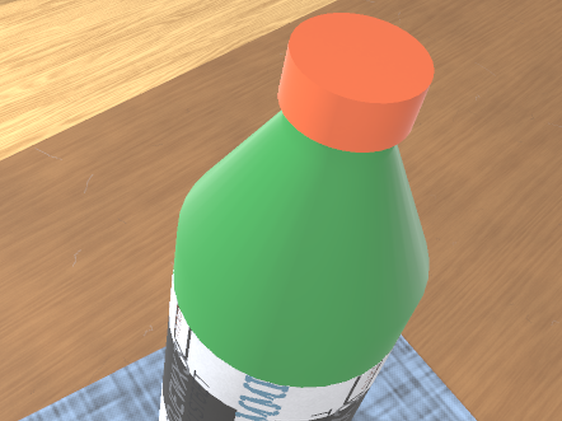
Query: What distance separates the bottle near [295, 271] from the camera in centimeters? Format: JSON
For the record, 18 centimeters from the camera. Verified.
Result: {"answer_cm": 18}
